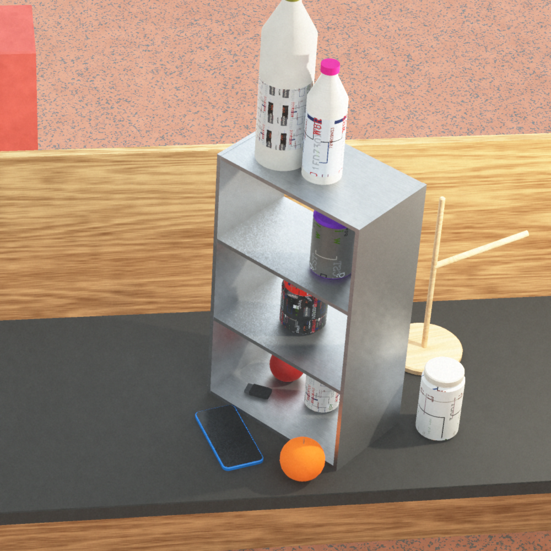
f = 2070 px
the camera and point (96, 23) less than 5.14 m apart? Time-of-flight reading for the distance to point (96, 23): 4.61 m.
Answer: Yes.
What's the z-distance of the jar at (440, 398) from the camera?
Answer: 2.62 m.
